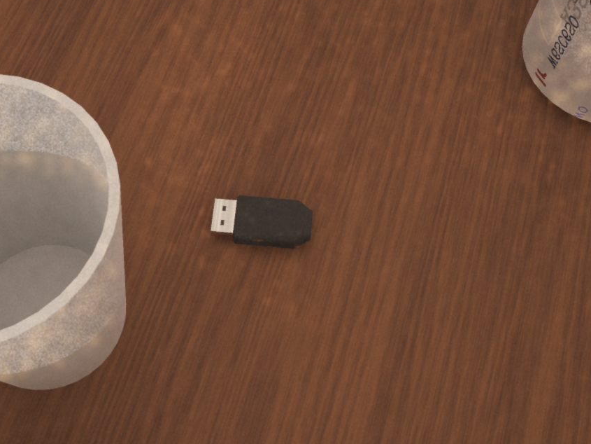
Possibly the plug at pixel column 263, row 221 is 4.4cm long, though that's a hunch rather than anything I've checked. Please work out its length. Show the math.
Distance ≈ 30.2 cm
Endpoints: (212, 217), (311, 225)
Span in pixels = √((311 − 212)² + (225 − 217)²) = 99 px
Focal length ≈ 780 px
Actual span = distance × span in pixels / focal length = 30.2 × 99 / 780 = 3.8 cm
